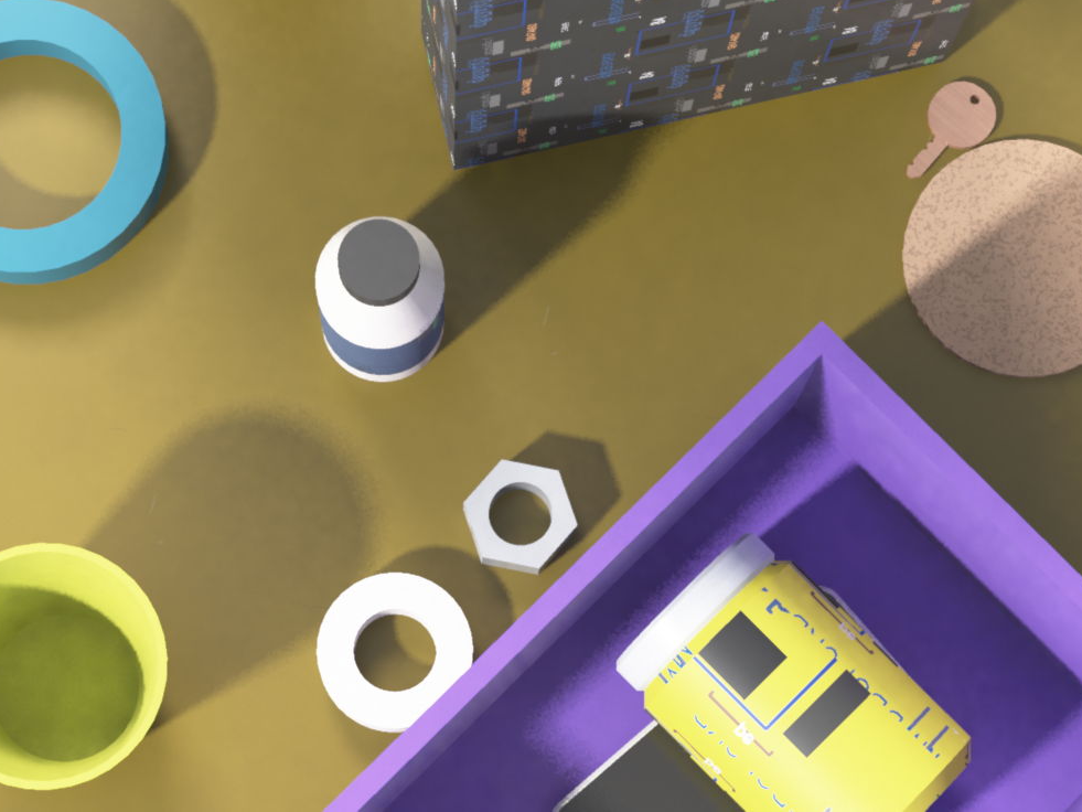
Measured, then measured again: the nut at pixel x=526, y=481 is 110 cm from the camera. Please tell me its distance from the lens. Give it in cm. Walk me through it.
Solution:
Distance from the camera = 110.0 cm (given)
There's nothing to calculate: the depth is 110.0 cm.
